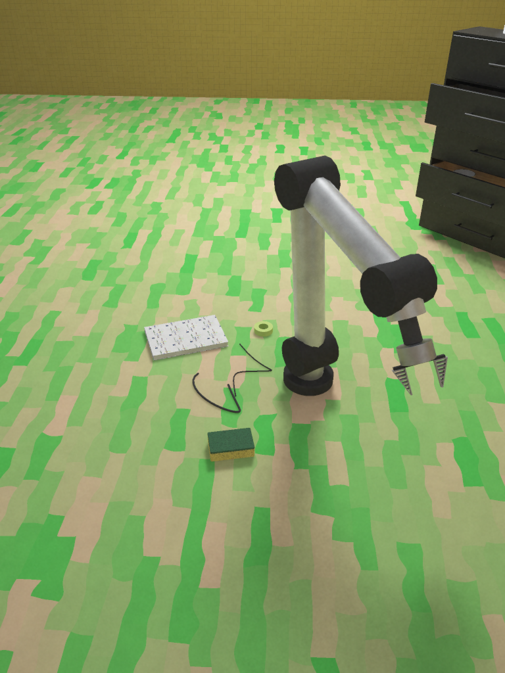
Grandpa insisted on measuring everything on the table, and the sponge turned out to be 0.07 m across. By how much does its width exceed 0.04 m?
0.03 m
